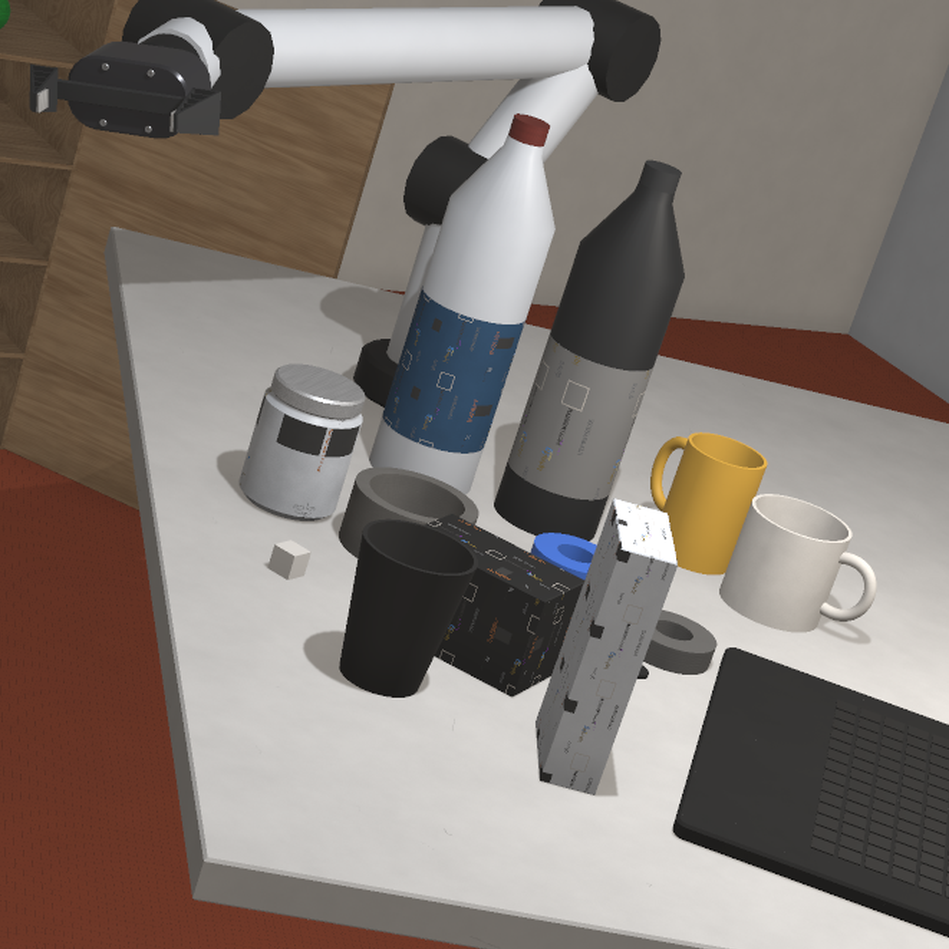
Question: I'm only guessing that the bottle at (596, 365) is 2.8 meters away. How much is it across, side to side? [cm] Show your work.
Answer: Distance ≈ 222.7 cm
Endpoints: (549, 332), (652, 366)
Size in the image = √((652 - 549)² + (366 - 332)²) = 108 px
Focal length ≈ 2800 px
Real size = distance × size in the image / focal length = 222.7 × 108 / 2800 = 8.6 cm
